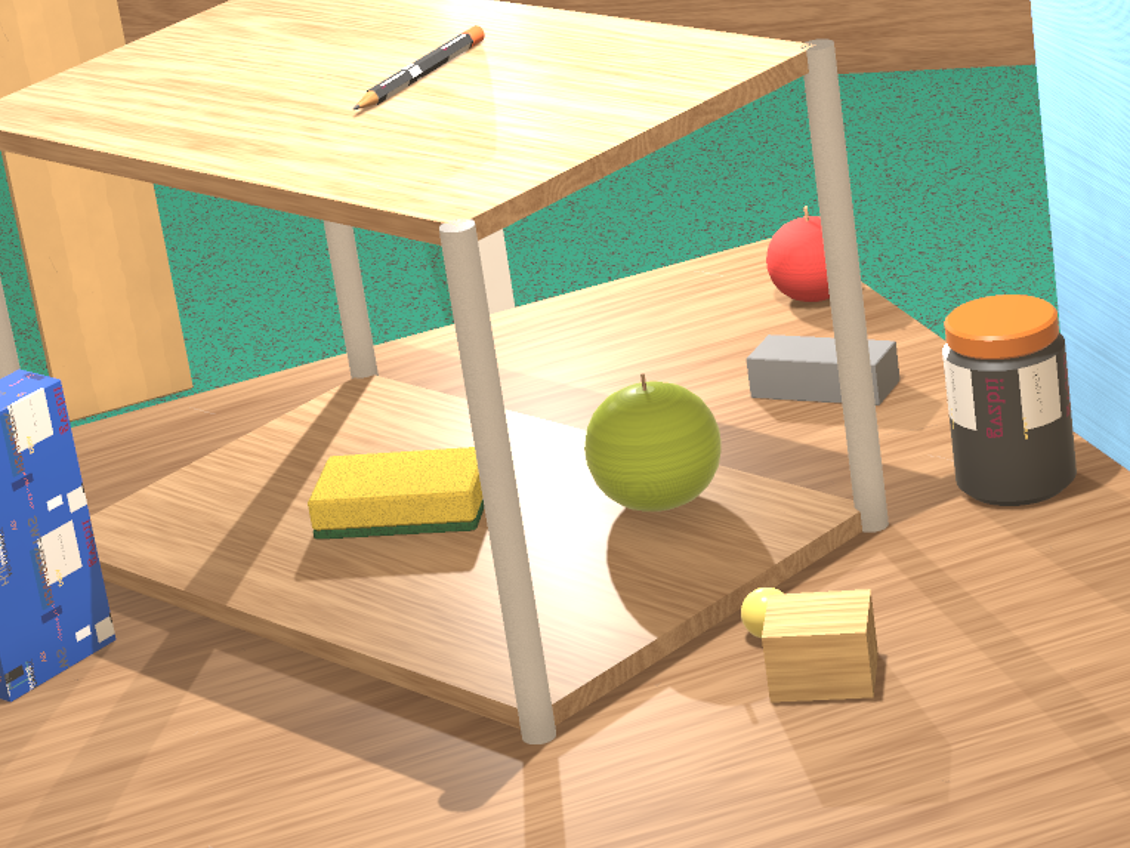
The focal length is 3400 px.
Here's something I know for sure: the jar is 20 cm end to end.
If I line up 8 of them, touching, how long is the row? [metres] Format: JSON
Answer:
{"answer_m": 1.6}
